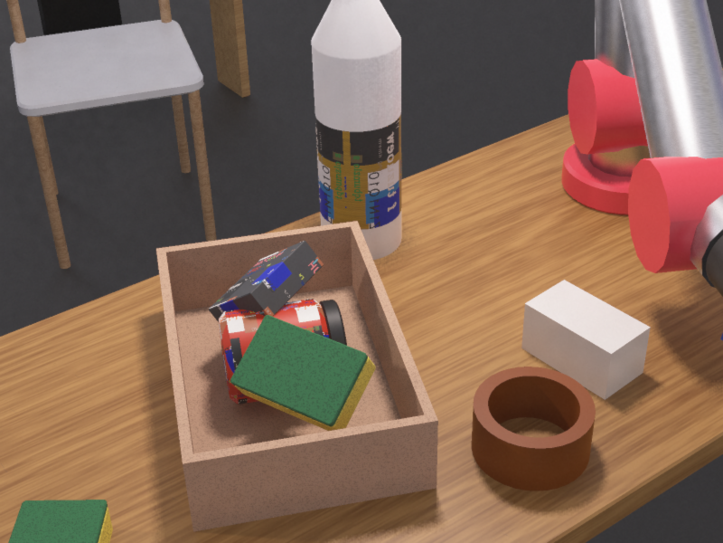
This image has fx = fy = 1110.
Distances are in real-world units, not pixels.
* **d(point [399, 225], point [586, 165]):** 24.1 centimetres
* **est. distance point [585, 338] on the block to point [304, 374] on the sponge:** 26.1 centimetres
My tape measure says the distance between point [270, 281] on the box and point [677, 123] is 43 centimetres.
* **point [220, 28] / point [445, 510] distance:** 312 centimetres
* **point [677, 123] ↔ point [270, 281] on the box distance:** 43 centimetres
